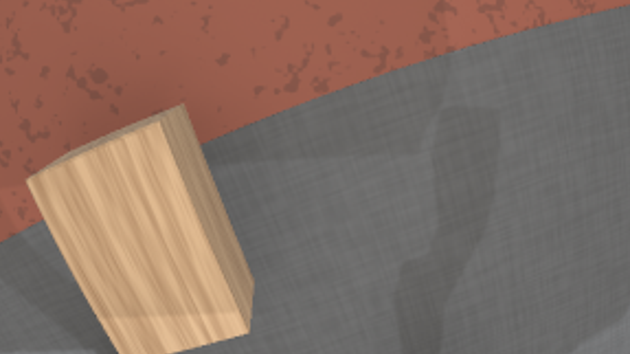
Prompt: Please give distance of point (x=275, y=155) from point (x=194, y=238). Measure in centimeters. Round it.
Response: ~4 centimeters

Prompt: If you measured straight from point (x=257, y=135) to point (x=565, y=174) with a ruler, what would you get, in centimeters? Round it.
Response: Roughly 10 centimeters.

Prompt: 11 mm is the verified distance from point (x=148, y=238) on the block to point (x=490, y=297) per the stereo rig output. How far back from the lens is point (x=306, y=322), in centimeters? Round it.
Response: I'd estimate 15 centimeters.

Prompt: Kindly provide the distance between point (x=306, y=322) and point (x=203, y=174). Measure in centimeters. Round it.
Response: Around 6 centimeters.

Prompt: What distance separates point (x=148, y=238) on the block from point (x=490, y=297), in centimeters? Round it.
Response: That 11 mm doesn't fit this picture. I'd estimate 11 centimeters.

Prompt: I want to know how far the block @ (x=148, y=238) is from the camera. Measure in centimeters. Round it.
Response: Its depth is about 11 centimeters.

